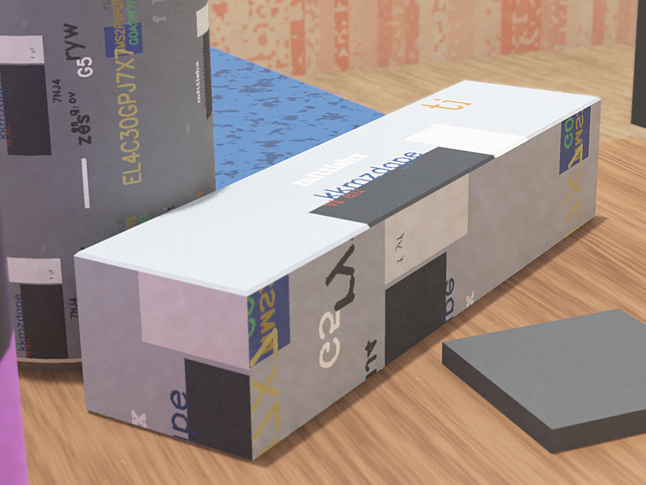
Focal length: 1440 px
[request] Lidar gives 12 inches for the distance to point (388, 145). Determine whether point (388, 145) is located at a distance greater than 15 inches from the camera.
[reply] nope
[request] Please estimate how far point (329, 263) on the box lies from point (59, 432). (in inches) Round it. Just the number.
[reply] 2
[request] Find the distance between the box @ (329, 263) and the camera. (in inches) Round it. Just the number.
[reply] 10
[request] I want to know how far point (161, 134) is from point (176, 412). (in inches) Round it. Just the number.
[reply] 2
